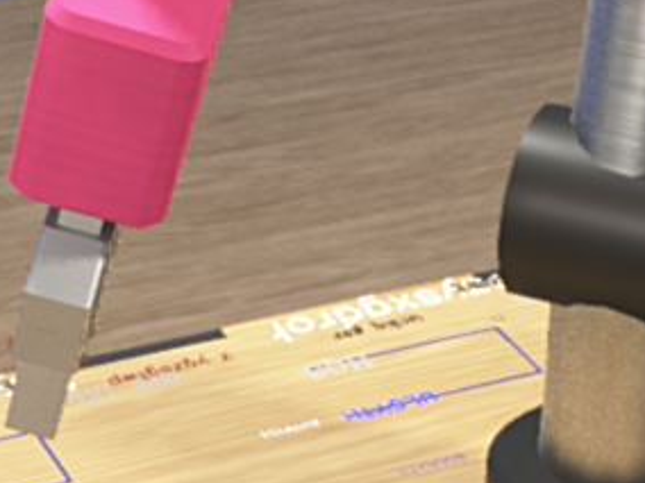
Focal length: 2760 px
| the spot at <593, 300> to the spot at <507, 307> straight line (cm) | 23.7 |
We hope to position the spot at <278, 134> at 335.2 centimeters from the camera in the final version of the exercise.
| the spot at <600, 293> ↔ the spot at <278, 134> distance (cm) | 210.4 |
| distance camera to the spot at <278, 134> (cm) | 309.4 |
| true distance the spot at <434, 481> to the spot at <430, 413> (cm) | 5.2 |
